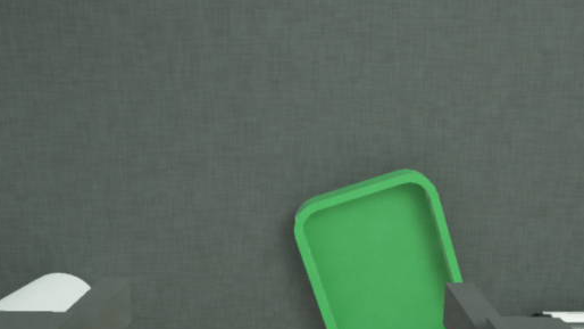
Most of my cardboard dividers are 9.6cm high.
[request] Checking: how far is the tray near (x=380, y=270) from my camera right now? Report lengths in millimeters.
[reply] 304 millimetres.
